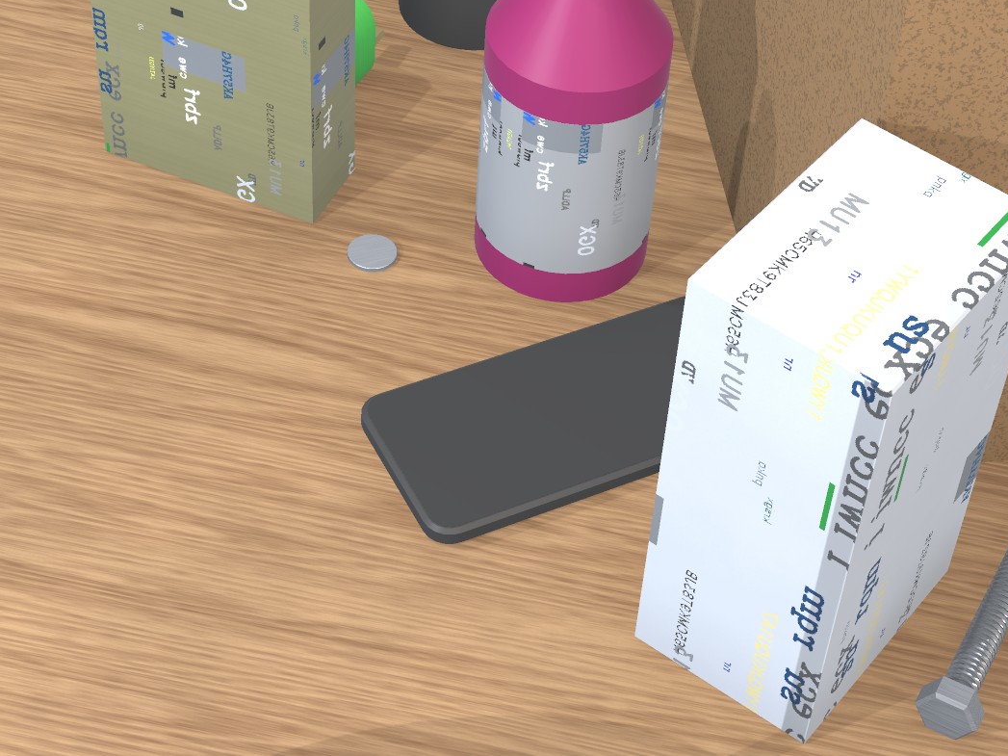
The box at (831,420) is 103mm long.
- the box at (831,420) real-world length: 103mm
